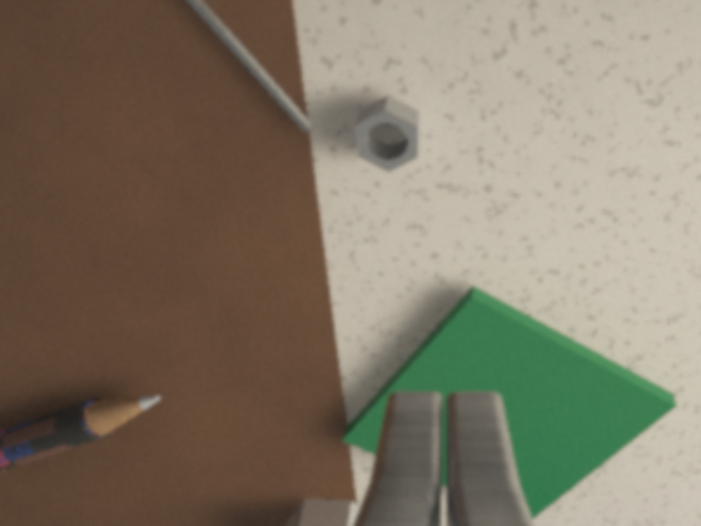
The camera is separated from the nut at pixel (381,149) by 0.23 meters.
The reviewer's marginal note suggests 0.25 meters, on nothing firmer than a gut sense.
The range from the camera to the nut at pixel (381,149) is 0.23 meters.
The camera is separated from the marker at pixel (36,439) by 0.309 meters.
